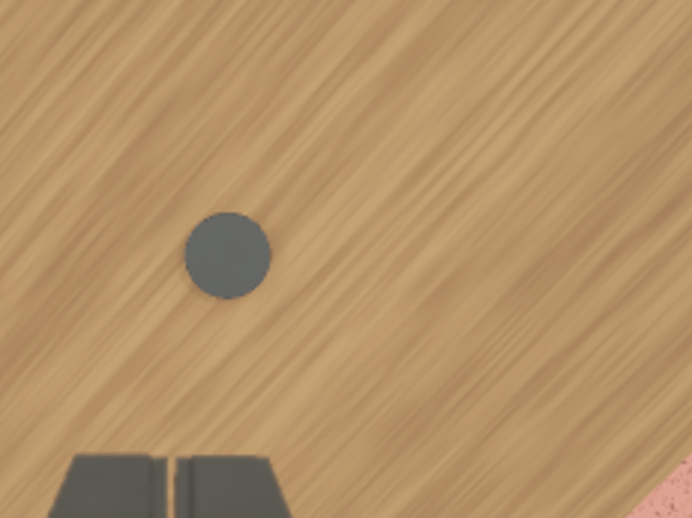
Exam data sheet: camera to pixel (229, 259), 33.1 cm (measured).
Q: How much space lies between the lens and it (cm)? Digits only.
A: 33.1
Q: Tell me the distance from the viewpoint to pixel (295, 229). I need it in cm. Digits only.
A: 33.6
